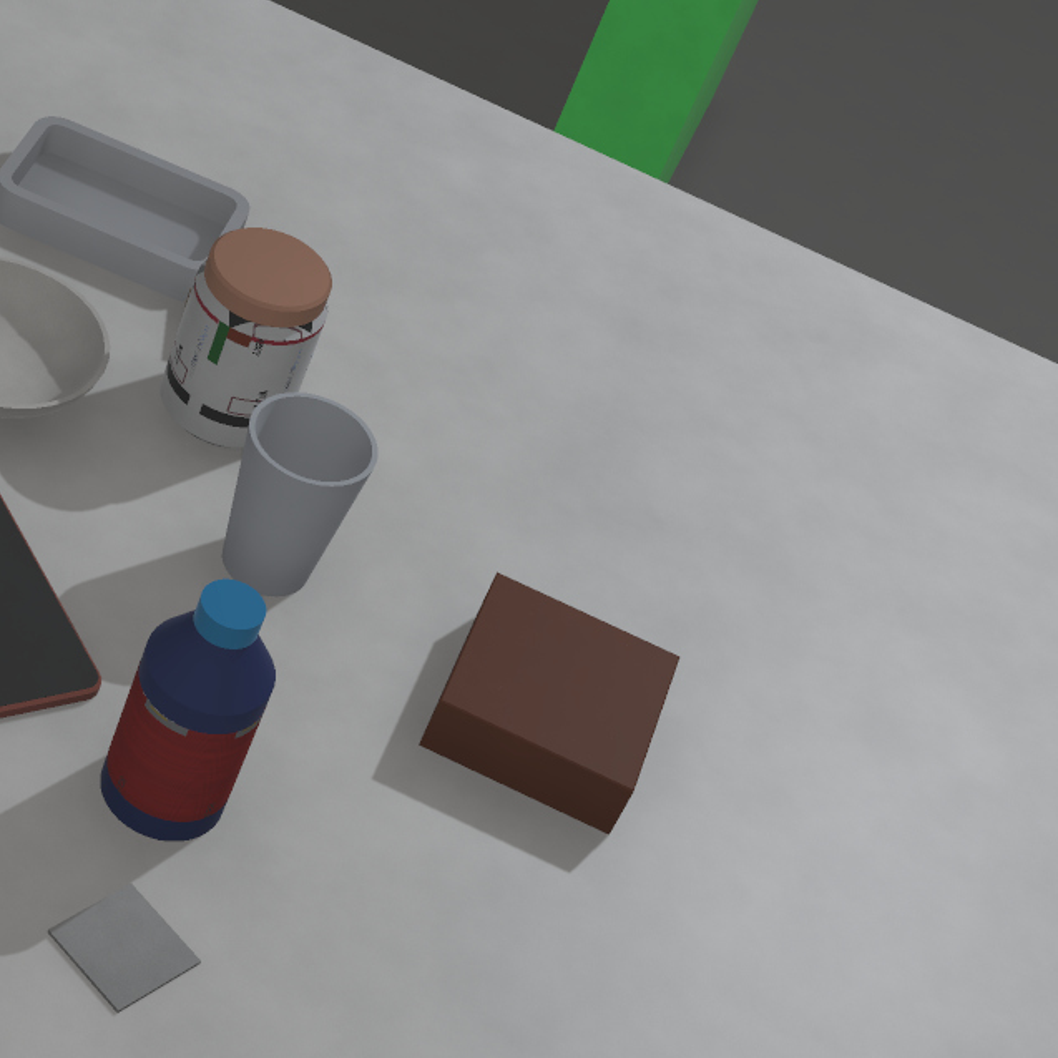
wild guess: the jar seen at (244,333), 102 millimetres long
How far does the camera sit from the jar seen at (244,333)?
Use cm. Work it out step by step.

Actual size ≈ 11.8 cm
Endpoints: (207, 440), (284, 235)
Apparent size = √((284 - 207)² + (440 - 235)²) = 219 px
Focal length ≈ 2630 px
Depth = focal length × actual size / apparent size = 2630 × 11.8 / 219 = 141.7 cm
